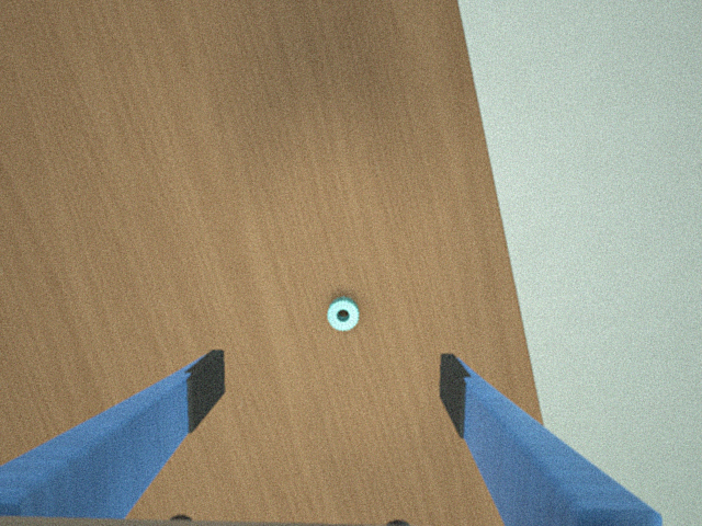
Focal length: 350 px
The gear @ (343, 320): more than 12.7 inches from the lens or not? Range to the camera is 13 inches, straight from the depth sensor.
yes

